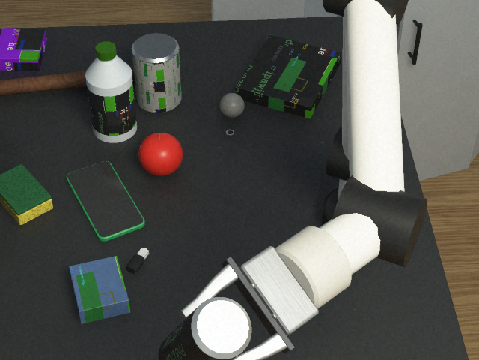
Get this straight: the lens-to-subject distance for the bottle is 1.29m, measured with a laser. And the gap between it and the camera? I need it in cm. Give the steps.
Depth ≈ 129.0 cm (given)
Answer: 129.0 cm
